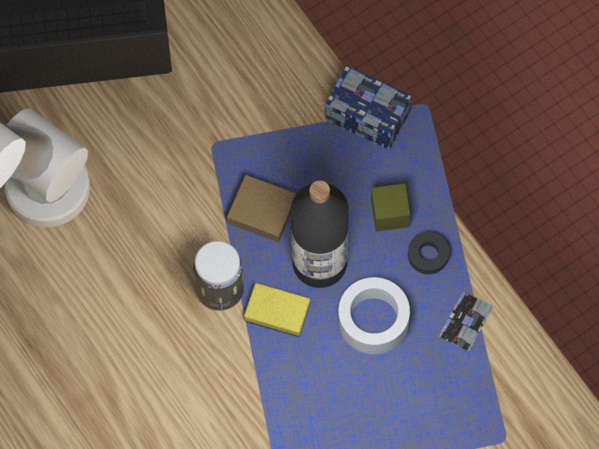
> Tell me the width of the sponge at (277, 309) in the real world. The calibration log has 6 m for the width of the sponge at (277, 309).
That 6 m doesn't fit this picture. I'd estimate 6 cm.
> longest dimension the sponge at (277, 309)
9 cm
